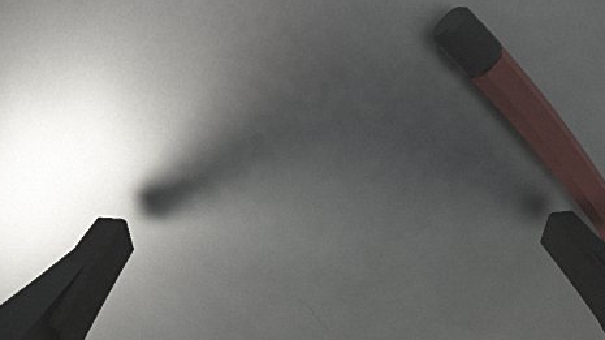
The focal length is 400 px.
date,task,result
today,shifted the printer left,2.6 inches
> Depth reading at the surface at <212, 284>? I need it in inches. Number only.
4.3
